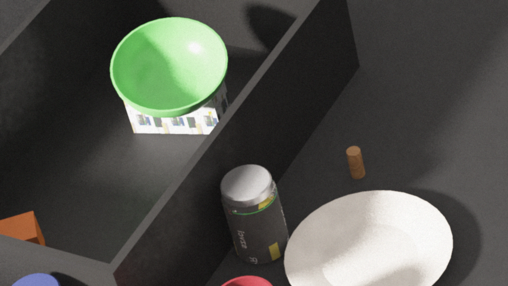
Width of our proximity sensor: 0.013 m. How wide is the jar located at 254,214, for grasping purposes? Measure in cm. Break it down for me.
Depth: about 216.6 cm
Edges: (227, 221), (281, 206)
Apparent span = sqrt((281 - 227)^2 + (221 - 206)^2) = 56 px
Focal length: about 1700 px
True span = depth * apparent span / focal length = 216.6 * 56 / 1700 = 7.1 cm
